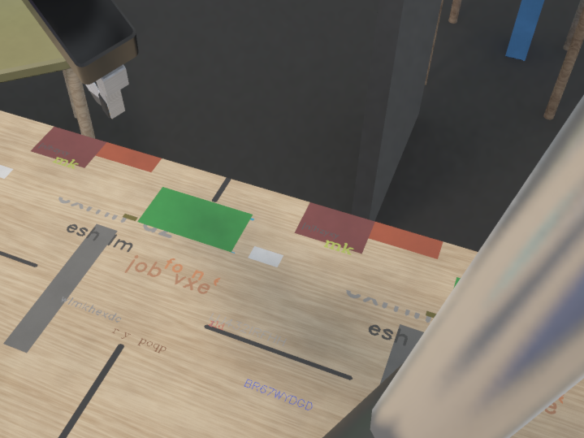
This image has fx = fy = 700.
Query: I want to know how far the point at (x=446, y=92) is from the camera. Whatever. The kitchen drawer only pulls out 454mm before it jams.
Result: ~2097mm
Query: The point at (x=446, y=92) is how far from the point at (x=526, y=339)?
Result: ~1912mm
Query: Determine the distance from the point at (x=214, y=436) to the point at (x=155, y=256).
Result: ~209mm
